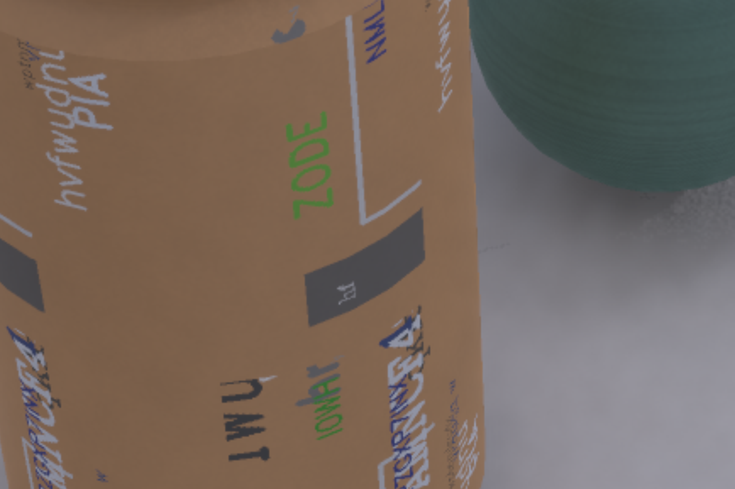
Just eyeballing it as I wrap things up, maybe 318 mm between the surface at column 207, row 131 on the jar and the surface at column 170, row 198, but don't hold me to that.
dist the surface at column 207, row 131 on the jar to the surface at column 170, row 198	11 mm
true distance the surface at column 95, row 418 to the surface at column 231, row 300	29 mm
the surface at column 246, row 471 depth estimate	399 mm
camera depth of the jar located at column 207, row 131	360 mm
